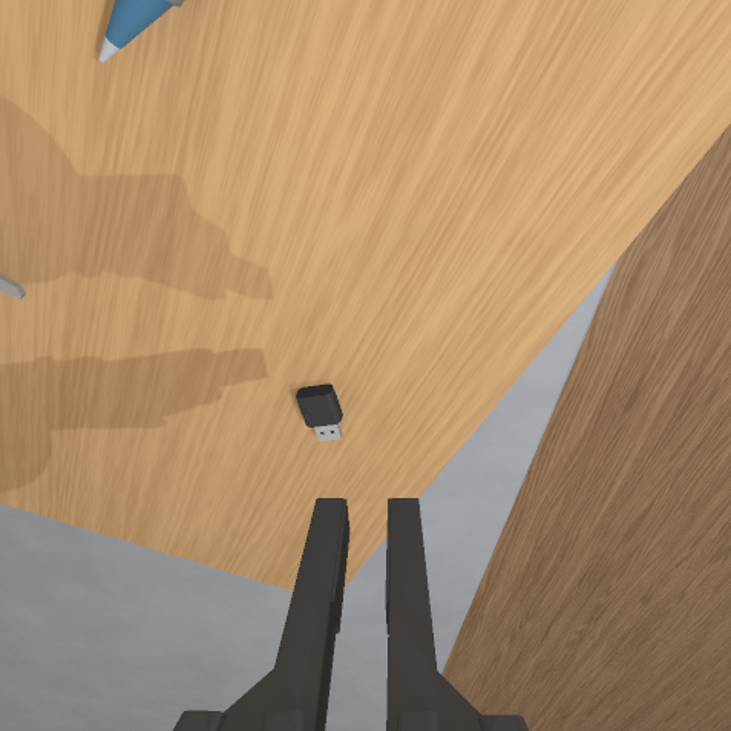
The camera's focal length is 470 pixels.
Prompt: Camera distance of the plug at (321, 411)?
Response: 0.227 m

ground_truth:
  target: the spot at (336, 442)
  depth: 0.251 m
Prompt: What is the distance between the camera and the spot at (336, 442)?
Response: 0.251 m

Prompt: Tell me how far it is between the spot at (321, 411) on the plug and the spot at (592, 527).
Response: 1.371 m

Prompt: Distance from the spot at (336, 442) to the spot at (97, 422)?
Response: 0.128 m

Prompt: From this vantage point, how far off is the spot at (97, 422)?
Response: 0.256 m

